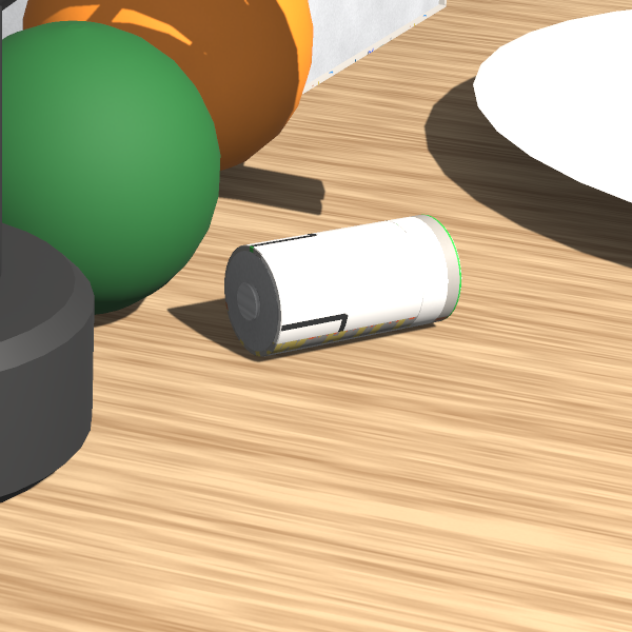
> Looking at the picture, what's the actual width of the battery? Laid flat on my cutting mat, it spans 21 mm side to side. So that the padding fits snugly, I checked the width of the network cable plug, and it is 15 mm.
21 mm
